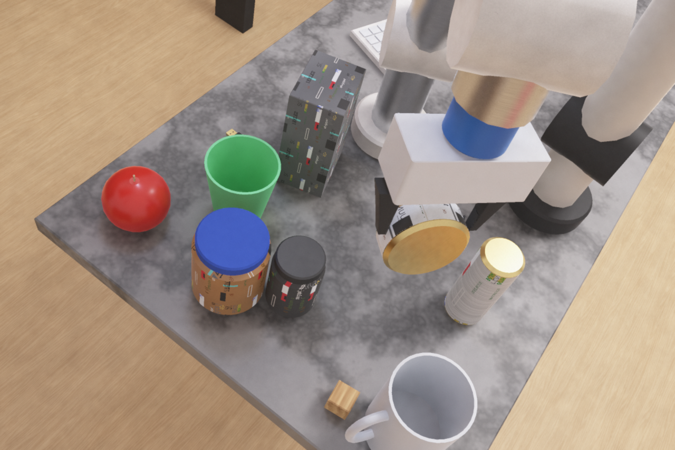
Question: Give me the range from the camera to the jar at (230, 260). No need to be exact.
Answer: Roughly 69 cm from the viewpoint.

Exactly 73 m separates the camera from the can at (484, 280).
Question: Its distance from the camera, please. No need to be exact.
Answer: About 73 cm, going by the photo. Is 73 m a typo?

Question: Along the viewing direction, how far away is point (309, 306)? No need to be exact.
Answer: Roughly 77 cm from the viewpoint.

